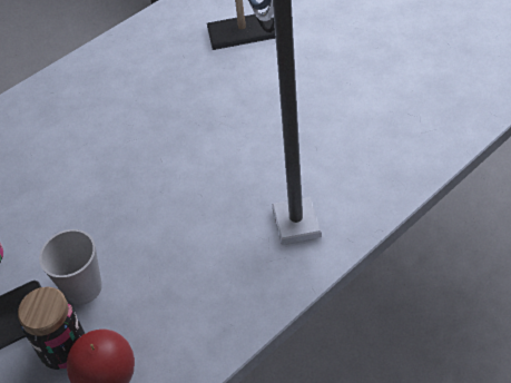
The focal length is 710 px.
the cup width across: 9.3 centimetres
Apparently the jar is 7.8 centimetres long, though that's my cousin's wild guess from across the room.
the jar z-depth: 79.8 centimetres
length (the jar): 8.4 centimetres
